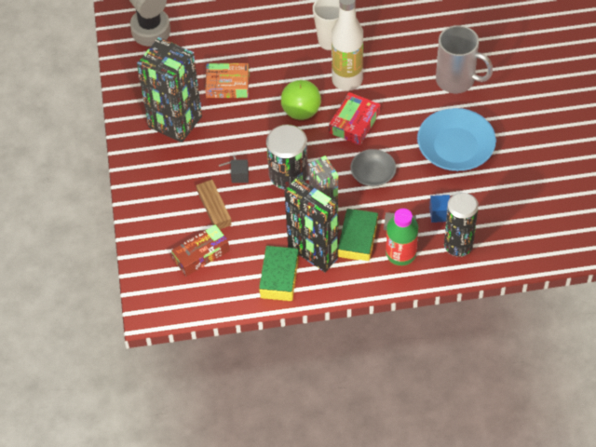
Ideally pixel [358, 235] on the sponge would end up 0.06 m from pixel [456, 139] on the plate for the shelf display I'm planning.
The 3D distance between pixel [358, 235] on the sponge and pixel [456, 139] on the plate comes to 0.3 m.
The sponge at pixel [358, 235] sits 2.62 m from the camera.
